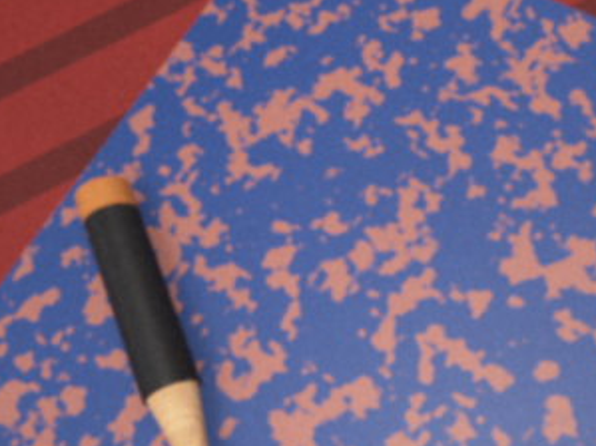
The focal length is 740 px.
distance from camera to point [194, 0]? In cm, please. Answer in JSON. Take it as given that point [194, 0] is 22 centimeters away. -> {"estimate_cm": 22}
